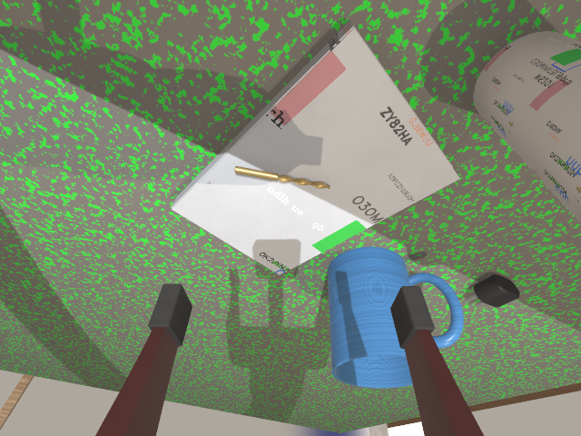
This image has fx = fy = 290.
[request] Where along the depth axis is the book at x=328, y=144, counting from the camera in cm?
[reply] approximately 20.4 cm
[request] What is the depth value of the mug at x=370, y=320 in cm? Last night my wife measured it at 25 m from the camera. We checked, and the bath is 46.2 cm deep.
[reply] About 24.8 cm, going by the photo. Is 25 m a typo?
